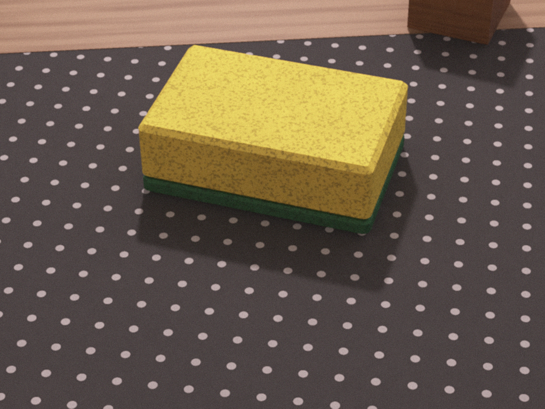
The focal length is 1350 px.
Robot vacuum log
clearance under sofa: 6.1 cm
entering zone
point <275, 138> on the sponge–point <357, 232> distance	4.4 cm
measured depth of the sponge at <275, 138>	46.8 cm
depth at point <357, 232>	47.4 cm
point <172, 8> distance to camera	58.6 cm
